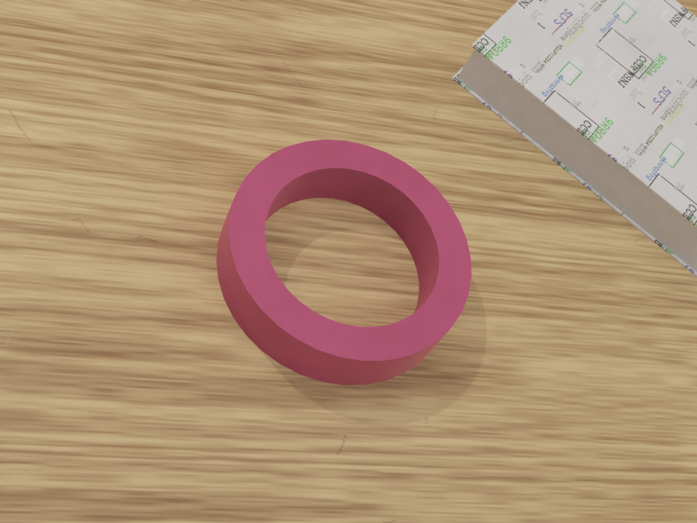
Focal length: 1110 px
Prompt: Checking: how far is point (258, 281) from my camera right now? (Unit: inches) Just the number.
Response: 17.2

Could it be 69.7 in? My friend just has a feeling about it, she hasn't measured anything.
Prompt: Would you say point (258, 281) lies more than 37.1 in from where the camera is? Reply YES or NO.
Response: NO

